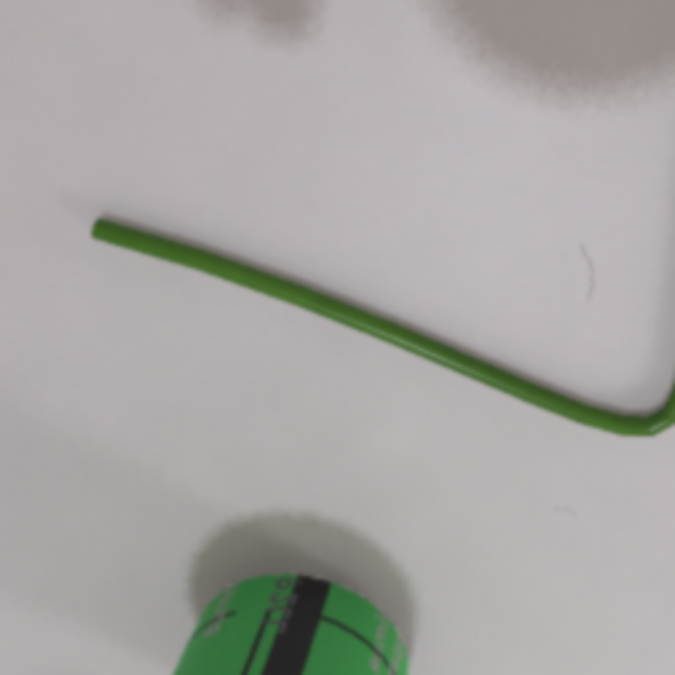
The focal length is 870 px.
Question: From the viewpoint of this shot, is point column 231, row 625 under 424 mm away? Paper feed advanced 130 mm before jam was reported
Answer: Yep.

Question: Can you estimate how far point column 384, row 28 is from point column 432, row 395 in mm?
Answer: Approx. 102 mm.

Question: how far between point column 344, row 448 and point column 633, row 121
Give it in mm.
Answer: Approx. 128 mm.

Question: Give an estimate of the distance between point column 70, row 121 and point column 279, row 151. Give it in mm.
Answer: Approx. 55 mm.

